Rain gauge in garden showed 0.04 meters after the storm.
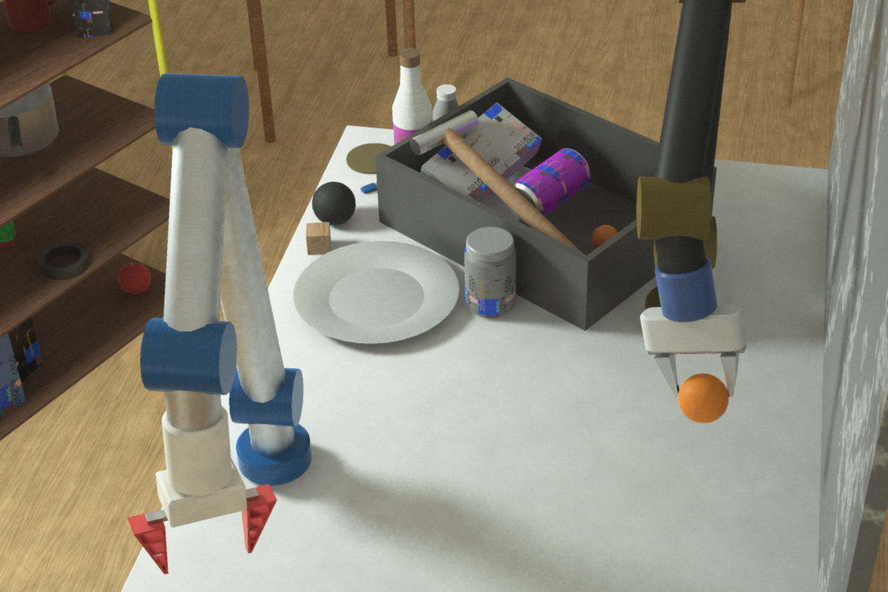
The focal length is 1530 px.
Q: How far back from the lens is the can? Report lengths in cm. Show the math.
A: Physical size ≈ 6.4 cm
Edge pixels: (541, 163), (568, 199)
Size in pixels = sqrt((568 - 541)^2 + (199 - 163)^2) = 45 px
Depth = focal length * physical size / size in pixels = 1530 * 6.4 / 45 = 217.6 cm
